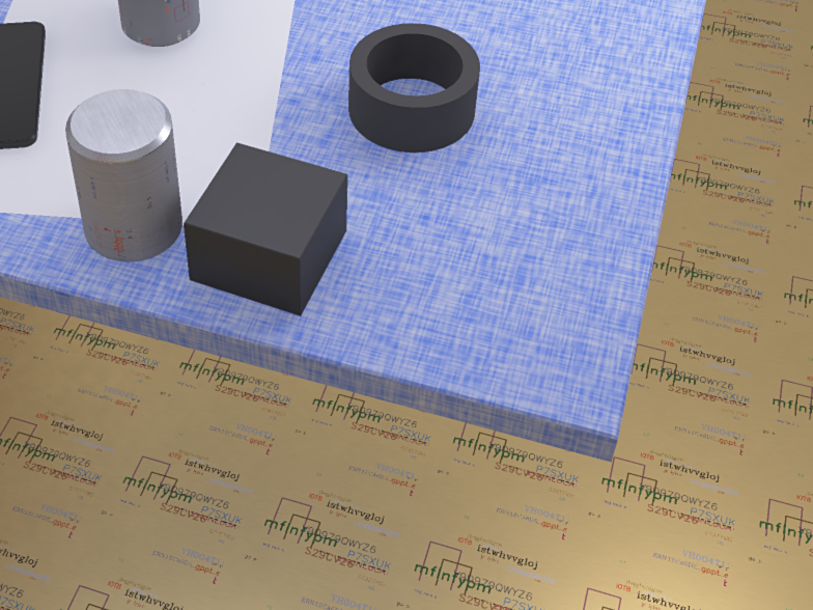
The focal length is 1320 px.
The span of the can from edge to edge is 2.8 inches.
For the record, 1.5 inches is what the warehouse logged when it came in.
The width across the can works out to 1.5 inches.
